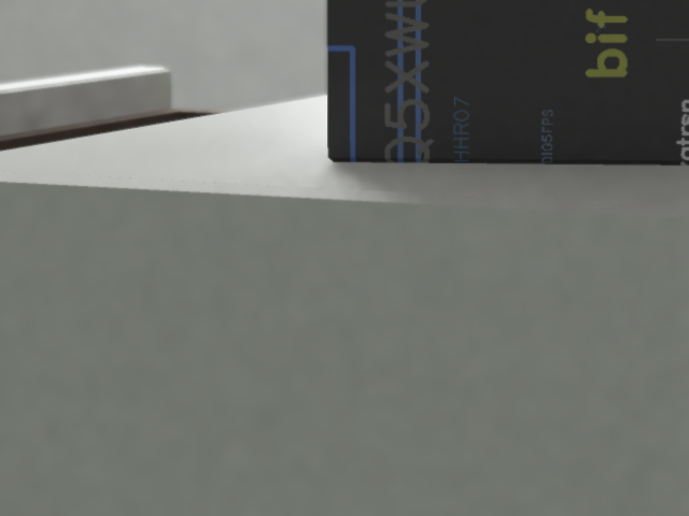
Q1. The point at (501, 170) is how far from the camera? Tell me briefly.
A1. Along the camera's viewing axis, the point at (501, 170) is 13.4 inches out.

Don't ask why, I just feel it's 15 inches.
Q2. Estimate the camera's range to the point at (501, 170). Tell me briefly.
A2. The point at (501, 170) is at a depth of 13.4 inches.

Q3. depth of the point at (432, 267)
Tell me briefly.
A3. The z-distance from the camera to the point at (432, 267) is 11.8 inches.

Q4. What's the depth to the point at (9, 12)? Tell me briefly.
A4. Seen from the camera, the point at (9, 12) lies at a depth of 128.6 inches.

